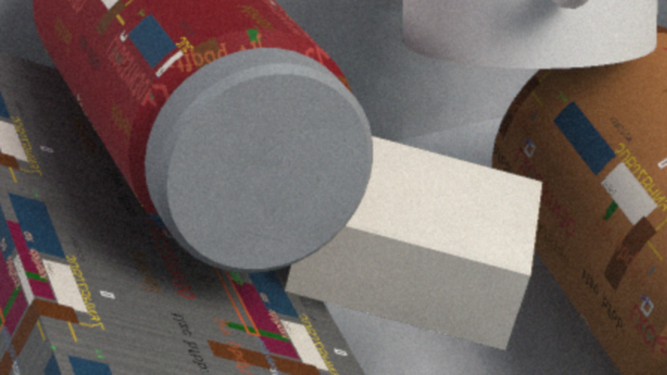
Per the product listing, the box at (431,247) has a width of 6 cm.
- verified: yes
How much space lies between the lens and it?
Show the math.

Actual size: about 6.0 cm (your figure)
Edges: (350, 219), (530, 268)
Size in pixels = sqrt((530 - 350)^2 + (268 - 219)^2) = 187 px
Focal length: about 1900 px
Depth = focal length * actual size / size in pixels = 1900 * 6.0 / 187 = 61.0 cm
